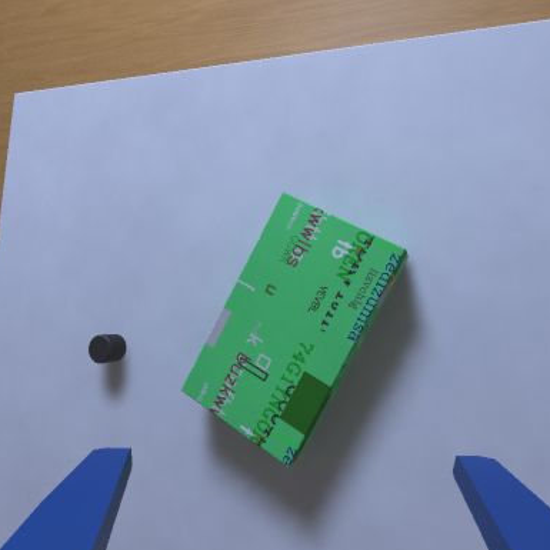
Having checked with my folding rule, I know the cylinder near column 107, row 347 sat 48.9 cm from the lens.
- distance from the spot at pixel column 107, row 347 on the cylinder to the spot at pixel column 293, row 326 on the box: 21.5 cm
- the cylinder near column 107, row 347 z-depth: 48.9 cm
